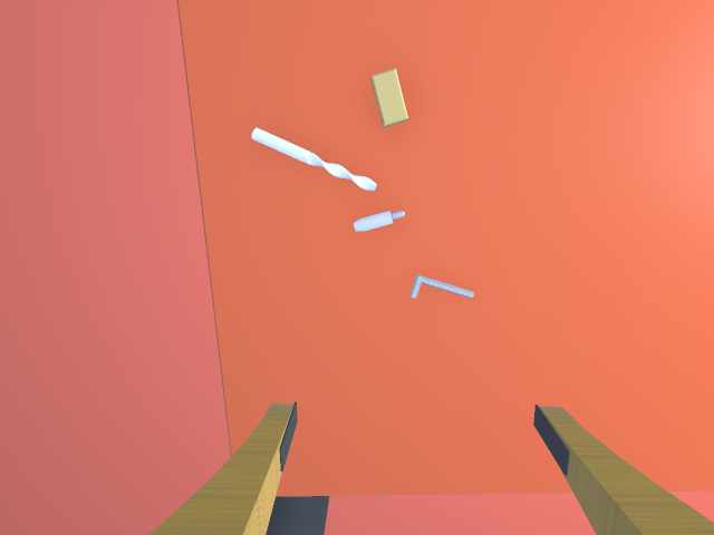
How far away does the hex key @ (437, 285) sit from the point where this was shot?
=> Approx. 37.7 centimeters.
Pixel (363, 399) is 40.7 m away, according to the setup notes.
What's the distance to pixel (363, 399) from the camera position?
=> 40.7 m can't be right. It looks like about 40.7 centimeters.
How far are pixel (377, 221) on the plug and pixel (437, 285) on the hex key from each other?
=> Approx. 7.7 centimeters.
